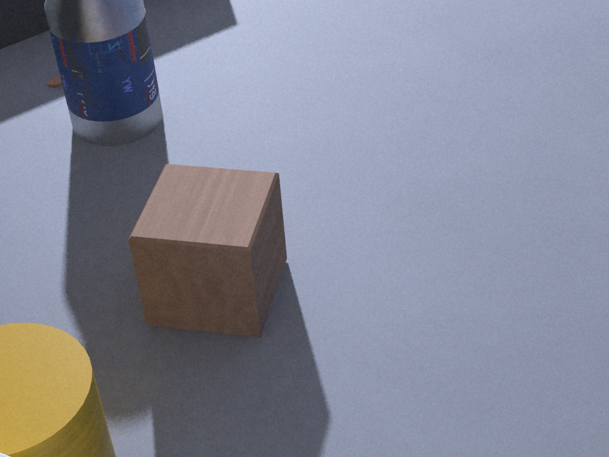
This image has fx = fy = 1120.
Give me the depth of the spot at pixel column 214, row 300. 44.3 centimeters
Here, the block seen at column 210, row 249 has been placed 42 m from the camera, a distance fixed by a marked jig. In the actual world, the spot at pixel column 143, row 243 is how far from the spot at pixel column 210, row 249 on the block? 2.7 centimeters
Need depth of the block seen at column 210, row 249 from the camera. About 42.5 centimeters, going by the photo. Is 42 m a typo?
